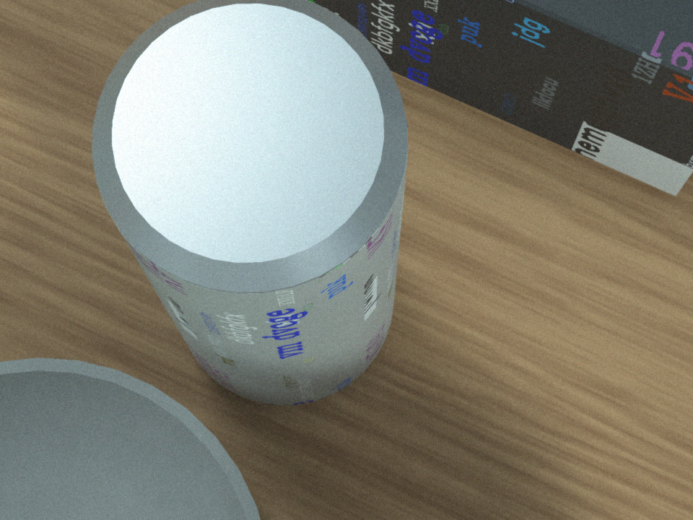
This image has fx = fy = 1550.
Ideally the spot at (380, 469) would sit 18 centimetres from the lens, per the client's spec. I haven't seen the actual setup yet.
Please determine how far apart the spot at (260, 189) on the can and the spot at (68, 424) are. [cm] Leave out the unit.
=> 13.6
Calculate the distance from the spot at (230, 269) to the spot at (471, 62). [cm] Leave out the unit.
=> 13.6
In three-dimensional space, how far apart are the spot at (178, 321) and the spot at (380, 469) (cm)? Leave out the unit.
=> 8.5
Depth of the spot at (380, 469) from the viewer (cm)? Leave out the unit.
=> 37.7
